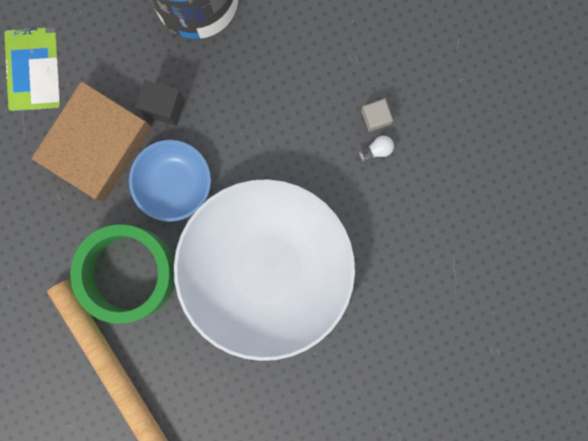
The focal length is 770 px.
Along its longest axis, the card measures 9 centimeters.
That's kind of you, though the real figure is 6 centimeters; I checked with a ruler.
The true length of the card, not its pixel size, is 6 centimeters.
